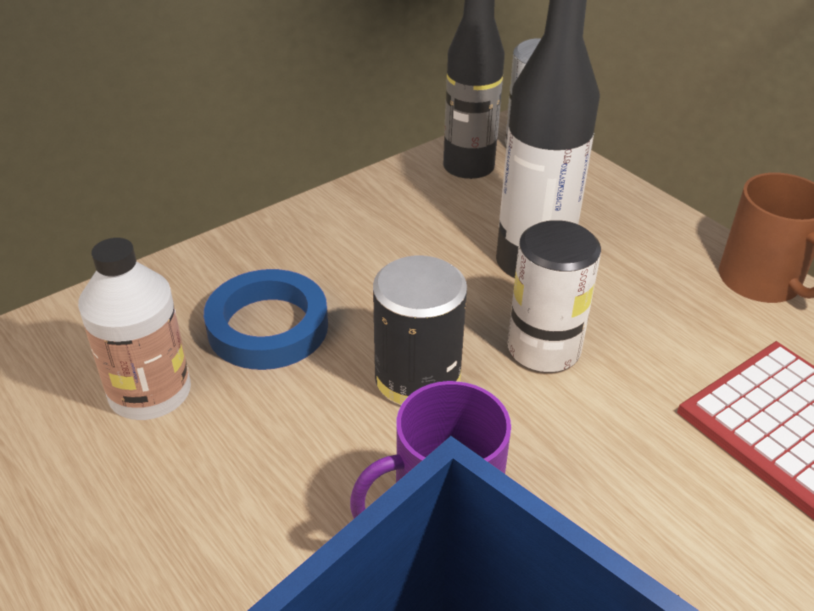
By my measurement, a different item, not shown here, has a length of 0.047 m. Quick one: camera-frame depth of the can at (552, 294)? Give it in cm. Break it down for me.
True size ≈ 13.2 cm
Opposite edges: (544, 372), (563, 220)
Size in the image = √((563 − 544)² + (372 − 220)²) = 153 px
Focal length ≈ 890 px
Distance from the camera = focal length × true size / size in the image = 890 × 13.2 / 153 = 76.8 cm
